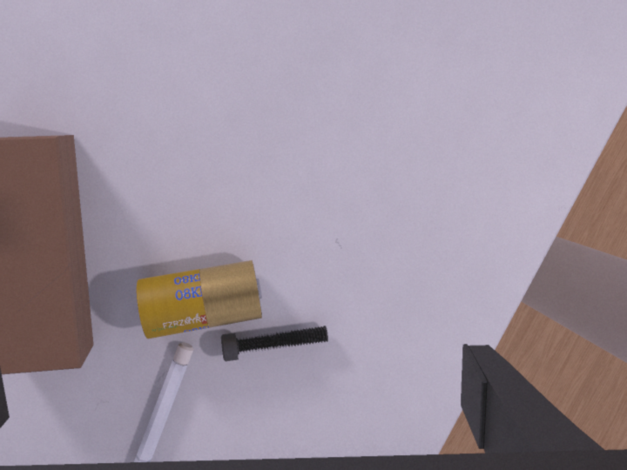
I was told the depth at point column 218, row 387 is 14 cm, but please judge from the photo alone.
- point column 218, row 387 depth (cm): 29.8
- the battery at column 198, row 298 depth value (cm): 26.3
